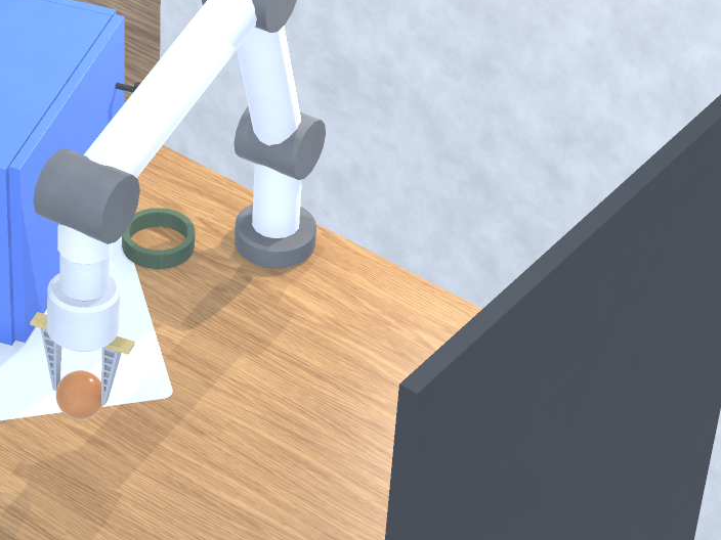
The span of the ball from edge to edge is 0.05 m.
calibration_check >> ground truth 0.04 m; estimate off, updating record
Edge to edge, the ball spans 0.04 m.
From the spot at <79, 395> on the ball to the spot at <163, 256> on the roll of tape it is 0.3 m.
